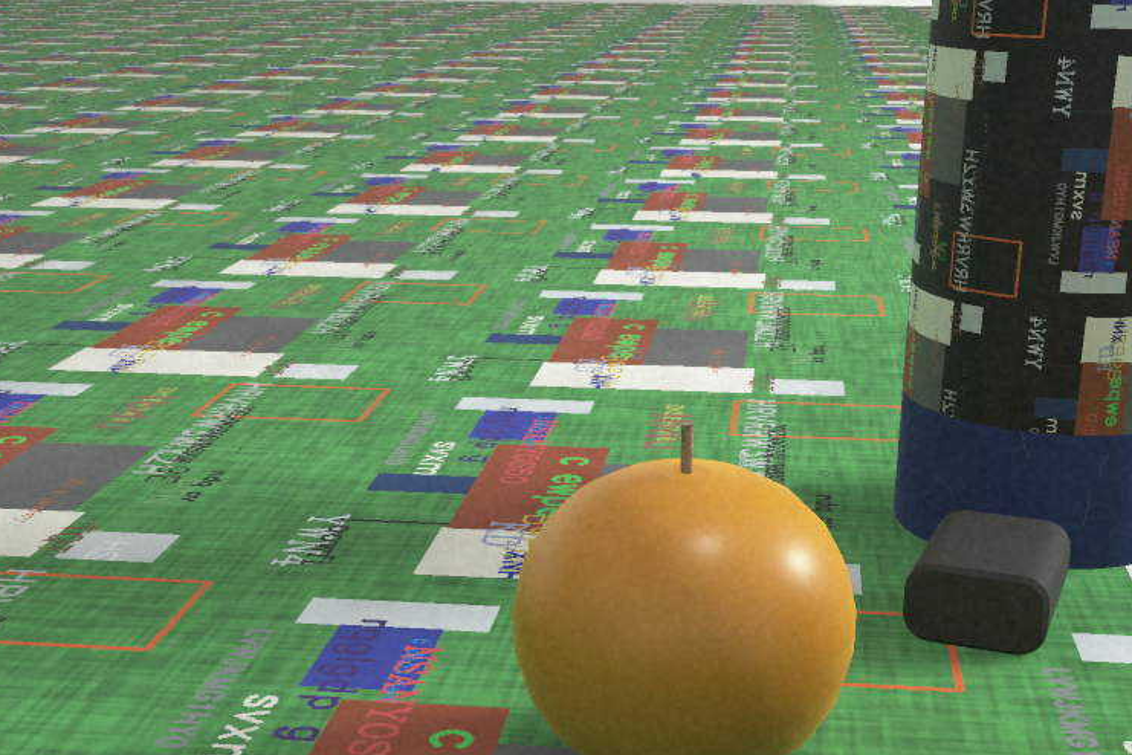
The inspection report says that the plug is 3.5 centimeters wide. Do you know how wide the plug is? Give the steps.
Real size ≈ 3.5 cm (given)
There's nothing to calculate: the width is 3.5 cm.
